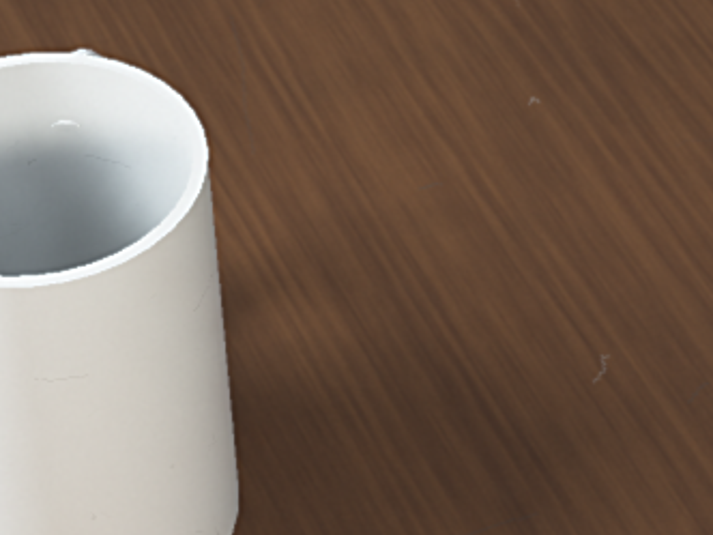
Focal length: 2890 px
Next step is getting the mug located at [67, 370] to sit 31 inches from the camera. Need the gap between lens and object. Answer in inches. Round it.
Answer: 24
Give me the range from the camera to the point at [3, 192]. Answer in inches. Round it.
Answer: 26
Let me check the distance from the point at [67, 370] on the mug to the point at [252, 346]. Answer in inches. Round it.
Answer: 5
